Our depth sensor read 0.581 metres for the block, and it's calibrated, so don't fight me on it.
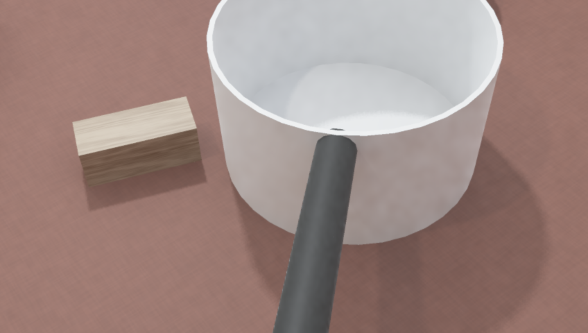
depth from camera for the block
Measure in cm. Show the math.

Distance from the camera: about 58.1 cm (your figure)
Answer: 58.1 cm
